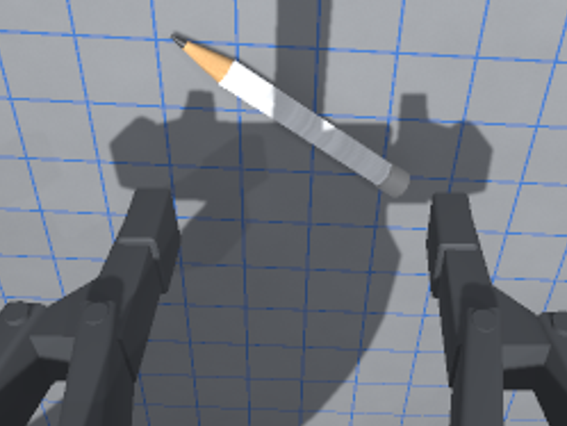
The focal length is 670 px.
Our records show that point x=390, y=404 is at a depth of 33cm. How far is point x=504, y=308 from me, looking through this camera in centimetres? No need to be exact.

about 12cm

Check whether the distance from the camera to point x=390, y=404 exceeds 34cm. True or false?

false

